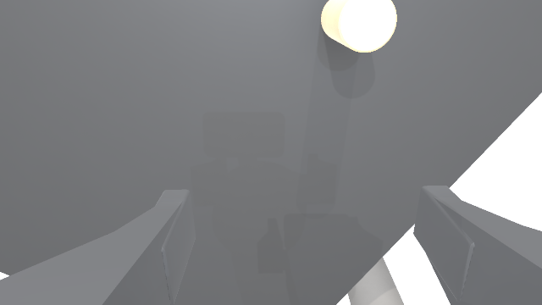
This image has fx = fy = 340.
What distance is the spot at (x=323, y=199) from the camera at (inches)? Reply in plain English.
Somewhere near 14.3 in.
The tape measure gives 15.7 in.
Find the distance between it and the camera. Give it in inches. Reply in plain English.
That's given as 15.7 in.
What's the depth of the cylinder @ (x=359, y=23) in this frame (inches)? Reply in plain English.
It's 9.3 in away.
